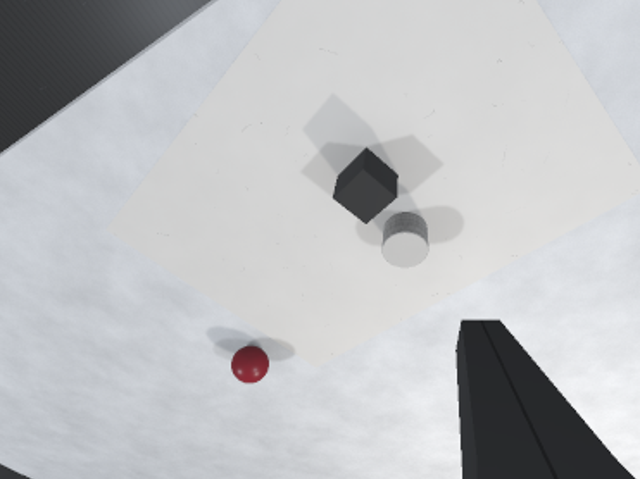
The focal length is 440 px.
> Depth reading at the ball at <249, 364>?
478 millimetres
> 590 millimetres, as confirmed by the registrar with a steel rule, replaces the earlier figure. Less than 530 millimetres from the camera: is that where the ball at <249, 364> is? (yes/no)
no
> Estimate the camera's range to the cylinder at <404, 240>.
431 millimetres
